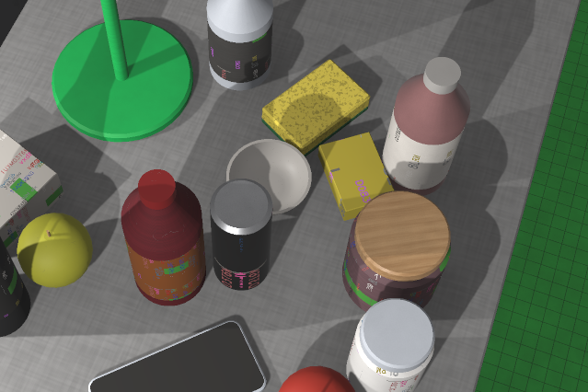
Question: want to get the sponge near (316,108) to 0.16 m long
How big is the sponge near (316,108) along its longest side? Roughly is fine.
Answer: Roughly 0.1 m.

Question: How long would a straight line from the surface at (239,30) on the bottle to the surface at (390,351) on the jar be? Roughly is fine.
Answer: Roughly 0.34 m.

